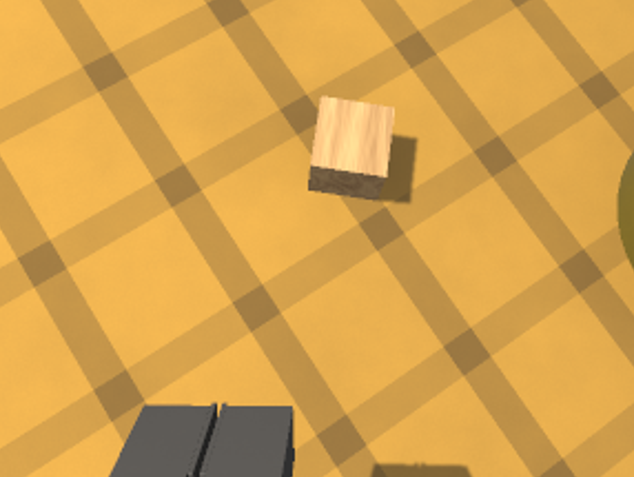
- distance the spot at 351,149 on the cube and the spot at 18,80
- 5.4 inches.
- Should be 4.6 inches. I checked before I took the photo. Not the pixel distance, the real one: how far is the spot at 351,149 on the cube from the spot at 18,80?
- 4.6 inches.
